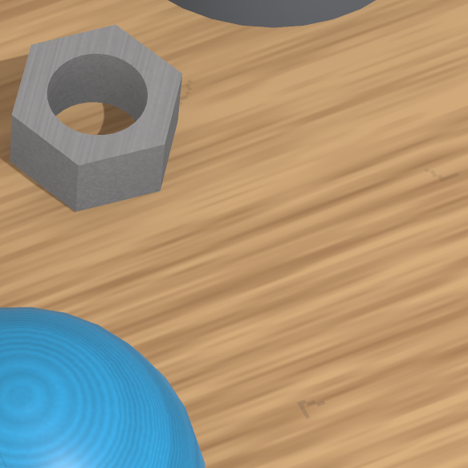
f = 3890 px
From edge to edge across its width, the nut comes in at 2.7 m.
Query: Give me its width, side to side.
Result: It looks closer to 2.7 cm, so I'd double-check that 2.7 m.
